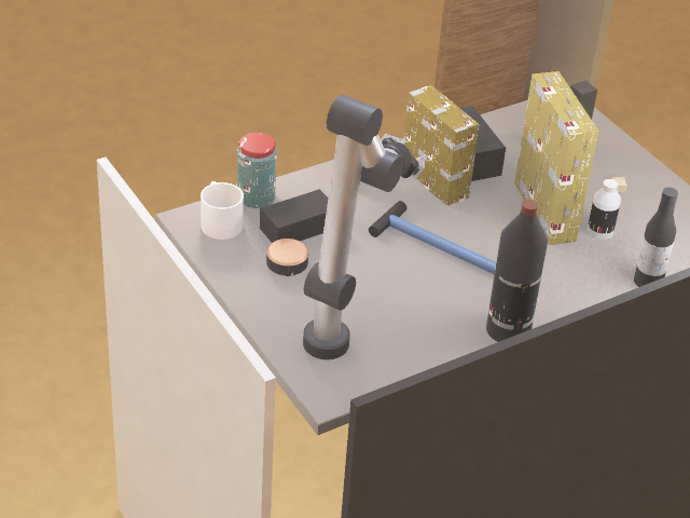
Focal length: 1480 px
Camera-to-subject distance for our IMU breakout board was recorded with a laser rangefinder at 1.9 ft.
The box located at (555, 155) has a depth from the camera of 9.9 ft.
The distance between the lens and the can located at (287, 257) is 9.8 ft.
